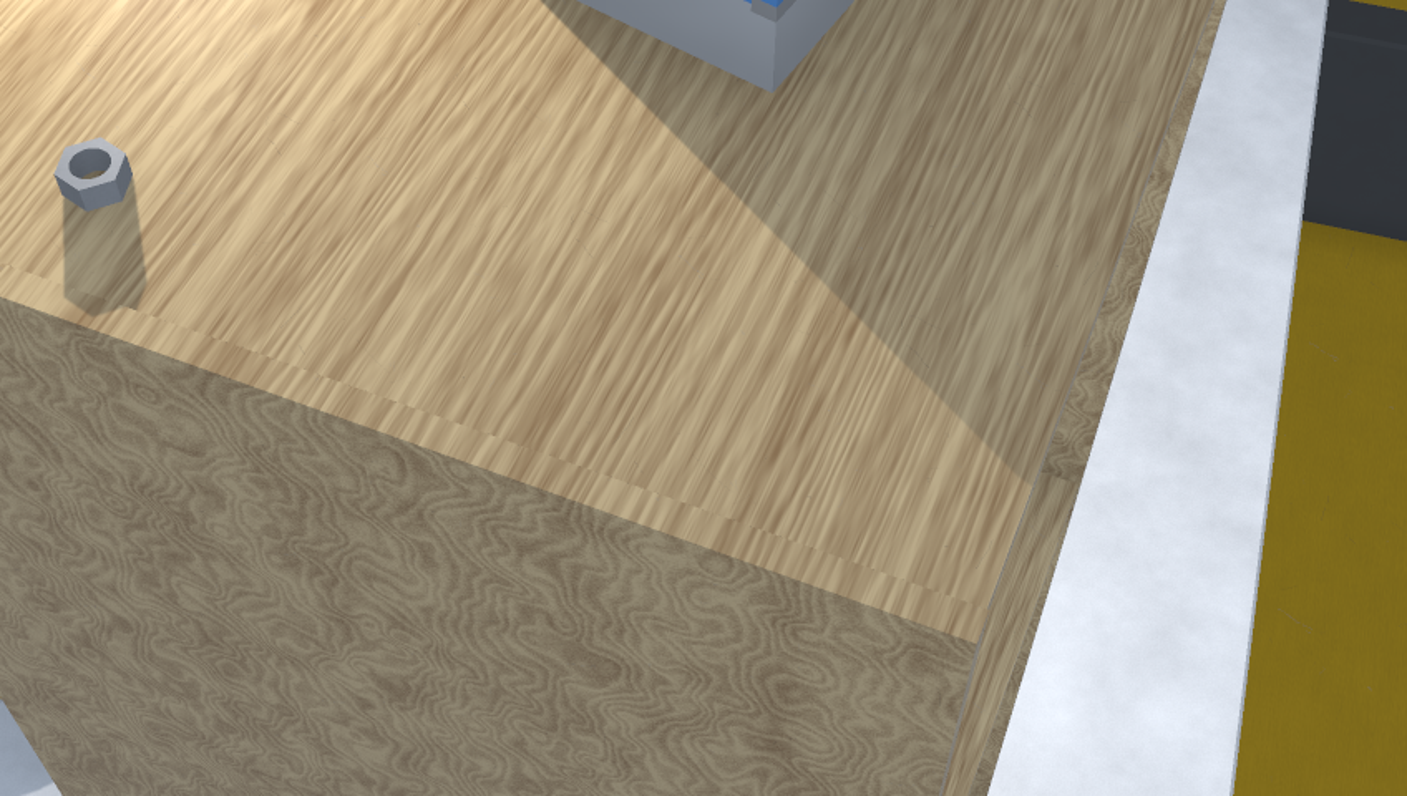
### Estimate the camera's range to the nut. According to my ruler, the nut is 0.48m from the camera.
0.48m.

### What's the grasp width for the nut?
0.017m.

